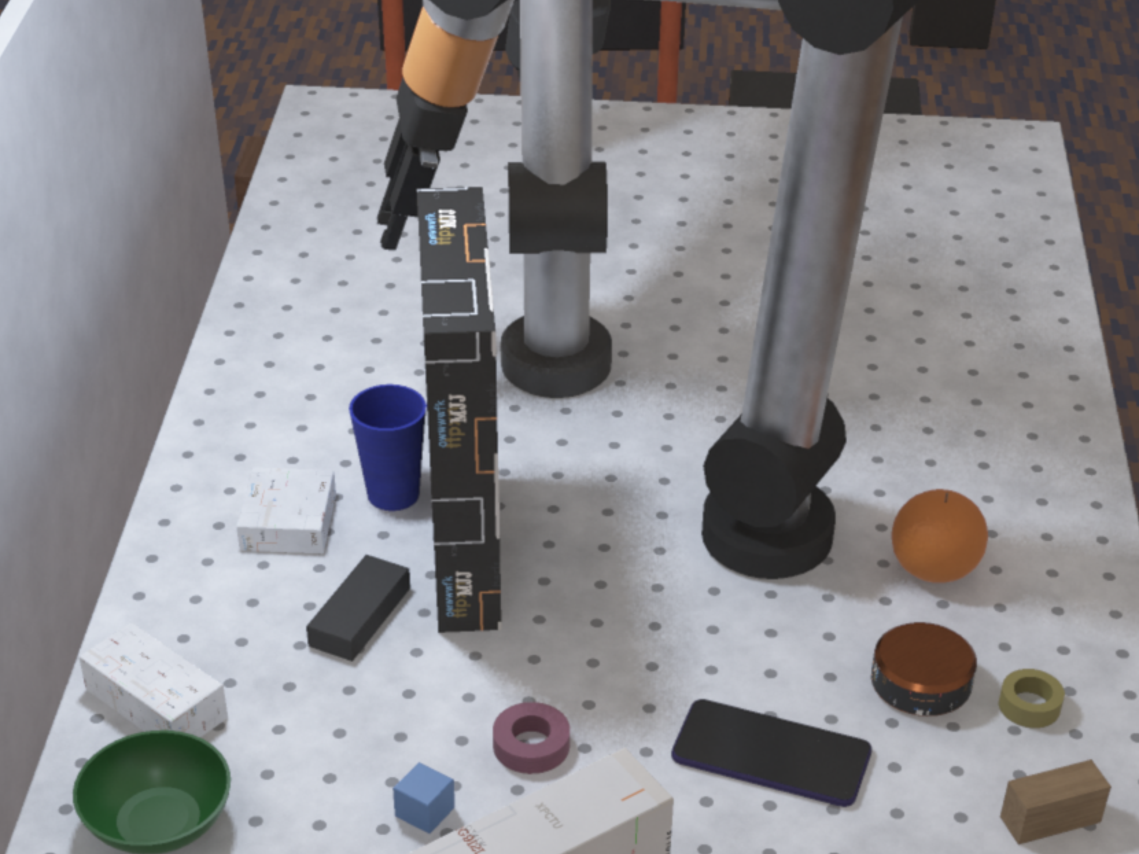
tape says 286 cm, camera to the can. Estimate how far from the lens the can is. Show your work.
Depth = 286.0 cm, as given
No estimate is needed, so the answer is 286.0 cm.
